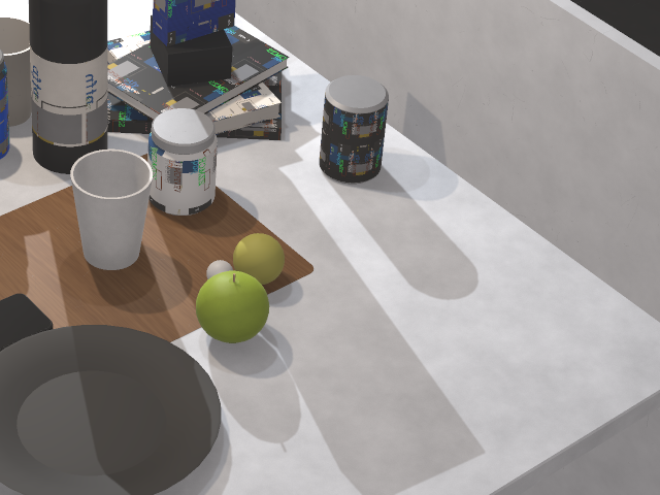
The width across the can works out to 0.07 metres.
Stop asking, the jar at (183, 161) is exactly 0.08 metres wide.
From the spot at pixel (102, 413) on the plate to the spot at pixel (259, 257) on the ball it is 0.27 metres.
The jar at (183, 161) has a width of 0.08 metres.
